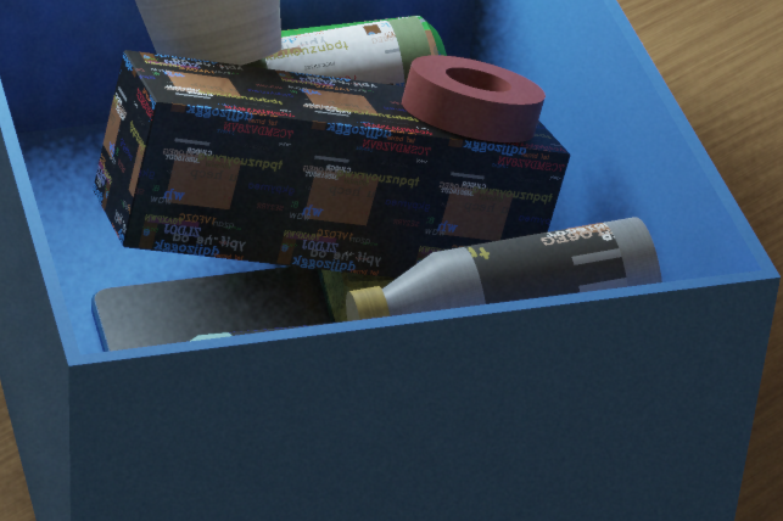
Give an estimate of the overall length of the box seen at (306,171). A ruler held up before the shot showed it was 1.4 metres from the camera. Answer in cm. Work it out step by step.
Depth ≈ 140.0 cm, as given
Edge pixels: (102, 145), (555, 205)
Size in the image = √((555 − 102)² + (205 − 145)²) = 457 px
Focal length ≈ 2930 px
Real size = depth × size in the image ÷ focal length = 140.0 × 457 ÷ 2930 = 21.8 cm
